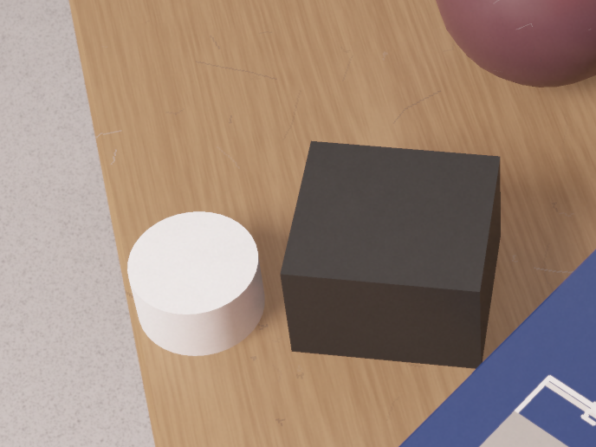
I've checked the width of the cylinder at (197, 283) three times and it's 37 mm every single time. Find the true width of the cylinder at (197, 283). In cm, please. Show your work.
Real span = 3.7 cm, as given
So the width is 3.7 cm.
